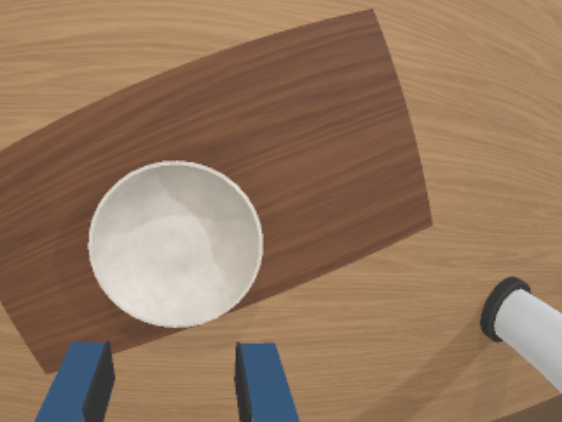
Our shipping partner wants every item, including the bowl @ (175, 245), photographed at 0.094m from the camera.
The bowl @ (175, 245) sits 0.316m from the camera.
